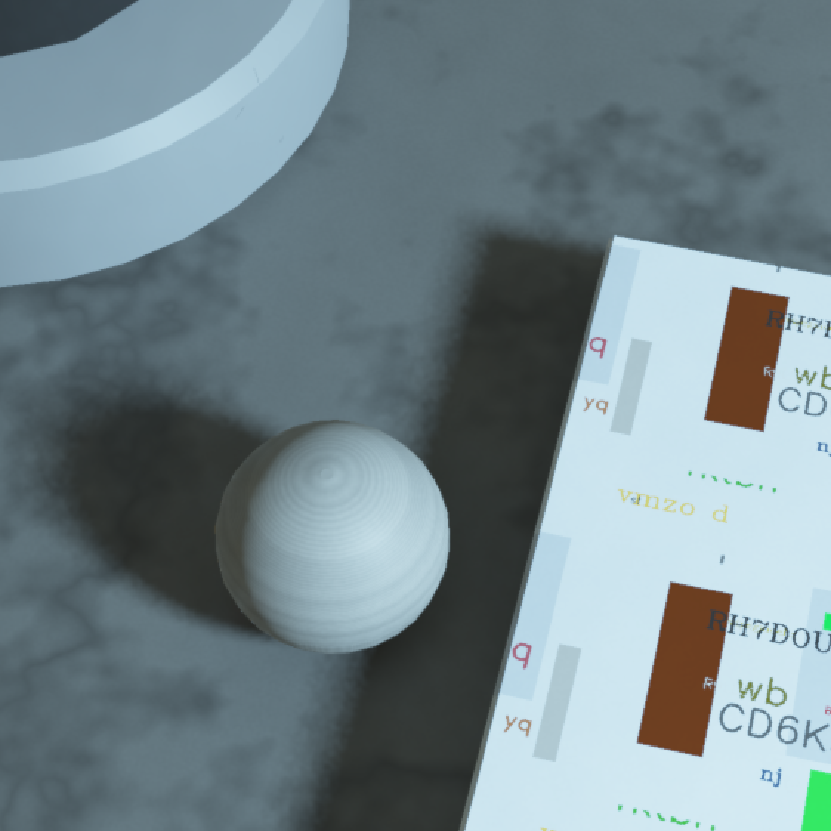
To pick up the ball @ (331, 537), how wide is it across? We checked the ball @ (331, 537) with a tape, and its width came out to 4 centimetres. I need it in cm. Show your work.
True size = 4.0 cm (as stated)
No estimate is needed, so the answer is 4.0 cm.
